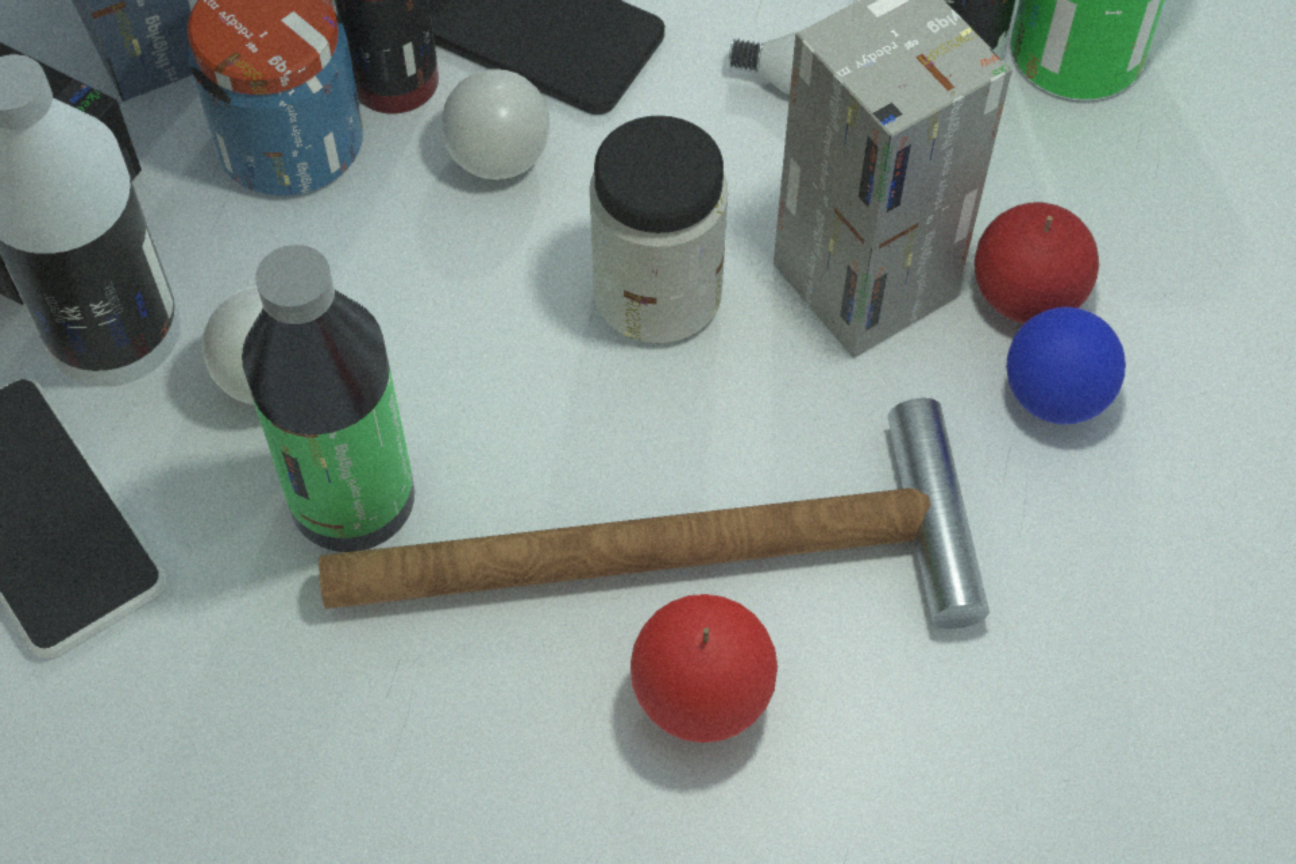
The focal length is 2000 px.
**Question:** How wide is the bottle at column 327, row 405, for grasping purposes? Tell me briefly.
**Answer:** The width of the bottle at column 327, row 405 is 0.059 m.

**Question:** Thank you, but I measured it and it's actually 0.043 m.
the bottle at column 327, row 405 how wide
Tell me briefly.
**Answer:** In reality, the bottle at column 327, row 405 is 0.043 m wide.

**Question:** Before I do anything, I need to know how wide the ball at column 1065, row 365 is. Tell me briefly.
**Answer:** In reality, the ball at column 1065, row 365 is 0.041 m wide.

